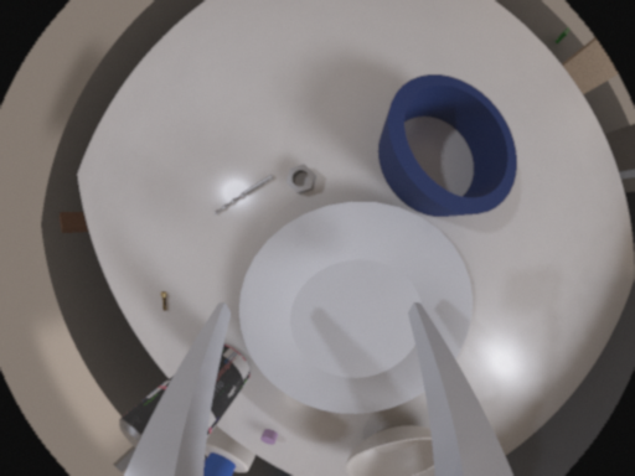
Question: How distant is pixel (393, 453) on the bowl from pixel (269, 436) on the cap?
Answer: They're about 6.2 in apart.

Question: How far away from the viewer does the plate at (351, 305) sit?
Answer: Its depth is about 6.2 in.

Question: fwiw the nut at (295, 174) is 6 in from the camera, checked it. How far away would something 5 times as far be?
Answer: Going by the figure you gave, it's 30 in.

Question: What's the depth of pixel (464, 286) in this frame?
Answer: 5.1 in.

